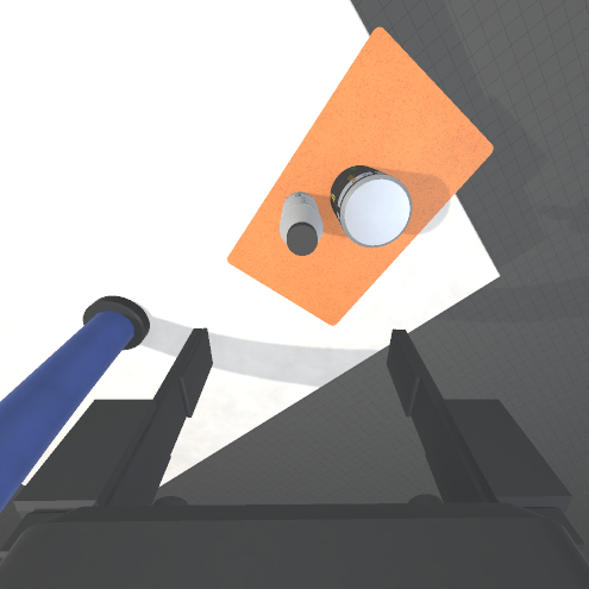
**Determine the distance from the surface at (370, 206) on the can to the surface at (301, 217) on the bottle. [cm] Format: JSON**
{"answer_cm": 7}

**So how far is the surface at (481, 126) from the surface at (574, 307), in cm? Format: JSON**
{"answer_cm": 92.6}

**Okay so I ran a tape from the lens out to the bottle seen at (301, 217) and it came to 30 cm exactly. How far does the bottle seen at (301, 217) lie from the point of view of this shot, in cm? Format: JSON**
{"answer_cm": 30}

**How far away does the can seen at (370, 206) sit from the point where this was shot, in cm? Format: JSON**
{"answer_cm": 29.7}

